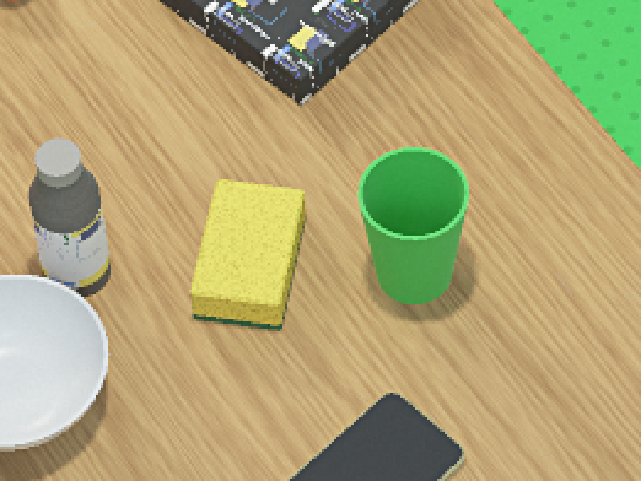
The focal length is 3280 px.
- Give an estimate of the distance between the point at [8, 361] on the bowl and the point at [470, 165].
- A string stretched from the point at [8, 361] on the bowl to the point at [470, 165] would measure 0.35 m.
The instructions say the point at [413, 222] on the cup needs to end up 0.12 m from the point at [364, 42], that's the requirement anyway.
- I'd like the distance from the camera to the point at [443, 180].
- The point at [443, 180] sits 2.23 m from the camera.
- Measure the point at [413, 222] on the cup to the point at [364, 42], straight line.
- The point at [413, 222] on the cup and the point at [364, 42] are 0.17 m apart.
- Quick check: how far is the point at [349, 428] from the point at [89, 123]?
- From the point at [349, 428] to the point at [89, 123] it is 0.32 m.
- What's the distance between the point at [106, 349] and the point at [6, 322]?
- In the real scene, the point at [106, 349] and the point at [6, 322] are separated by 0.09 m, point to point.
